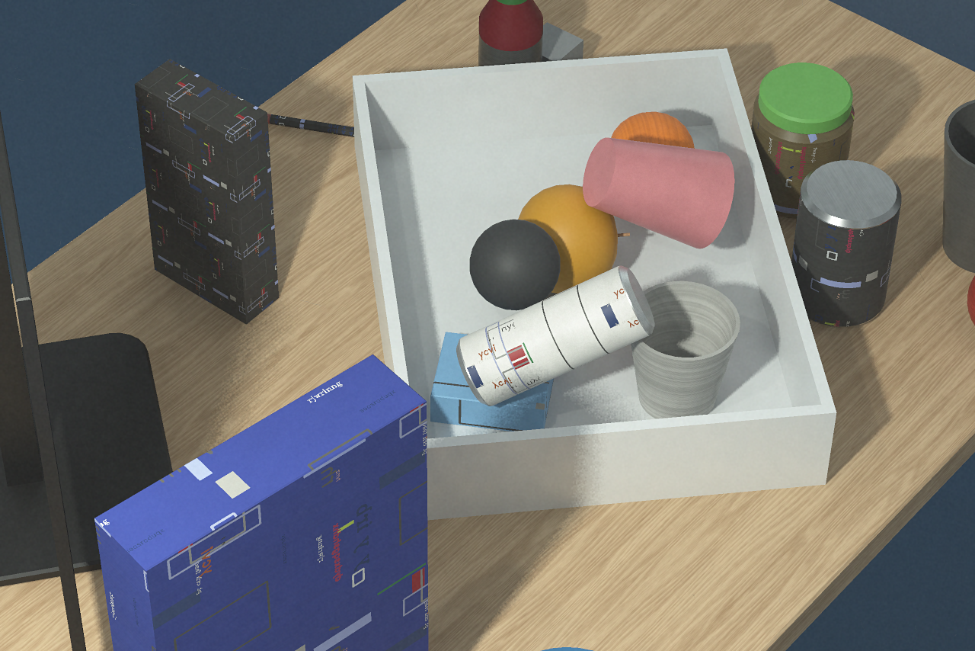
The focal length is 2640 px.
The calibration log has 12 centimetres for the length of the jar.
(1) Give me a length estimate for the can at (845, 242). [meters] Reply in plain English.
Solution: The longest visible dimension of the can at (845, 242) is 0.13 metres.
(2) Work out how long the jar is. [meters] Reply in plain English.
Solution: The overall length of the jar works out to 0.12 metres.
